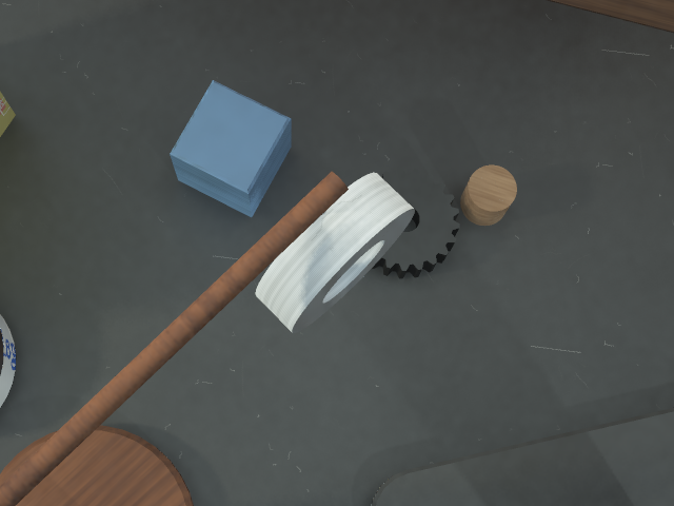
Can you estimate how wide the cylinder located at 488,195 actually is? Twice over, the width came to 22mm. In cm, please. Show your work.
Real size ≈ 2.2 cm, as given
No estimate is needed, so the answer is 2.2 cm.
